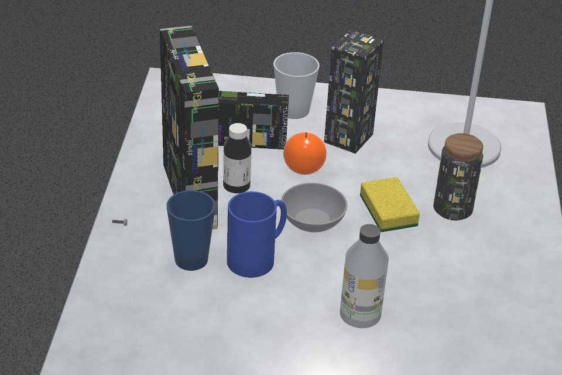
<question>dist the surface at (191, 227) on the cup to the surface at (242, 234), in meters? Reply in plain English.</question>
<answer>Close to 0.08 m.</answer>
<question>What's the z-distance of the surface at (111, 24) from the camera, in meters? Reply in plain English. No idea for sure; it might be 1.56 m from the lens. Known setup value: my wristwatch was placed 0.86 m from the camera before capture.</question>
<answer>Maybe 3.88 m.</answer>
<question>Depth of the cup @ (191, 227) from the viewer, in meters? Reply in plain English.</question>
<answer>It's about 1.75 m away.</answer>
